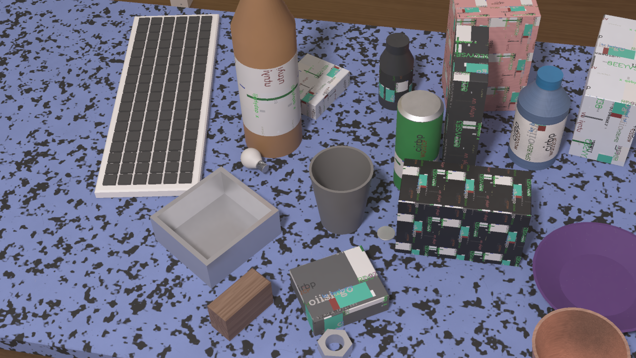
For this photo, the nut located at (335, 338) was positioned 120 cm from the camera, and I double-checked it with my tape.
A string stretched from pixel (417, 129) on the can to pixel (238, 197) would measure 31.7 cm.
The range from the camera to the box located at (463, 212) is 121.6 cm.
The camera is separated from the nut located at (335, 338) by 120 cm.
